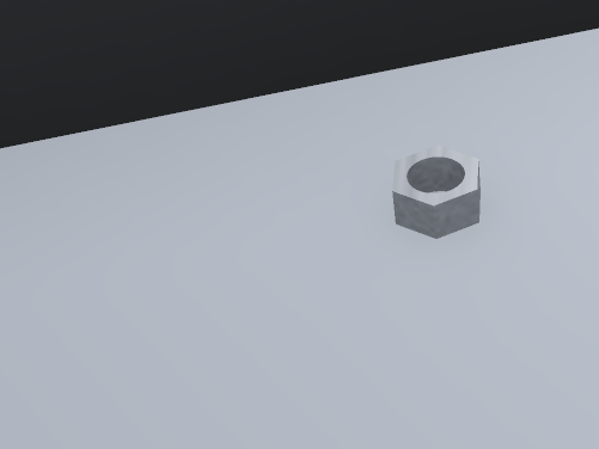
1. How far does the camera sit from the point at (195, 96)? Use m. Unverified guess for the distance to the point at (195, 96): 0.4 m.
Looks like 0.32 m.
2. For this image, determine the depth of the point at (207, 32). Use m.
Close to 0.313 m.
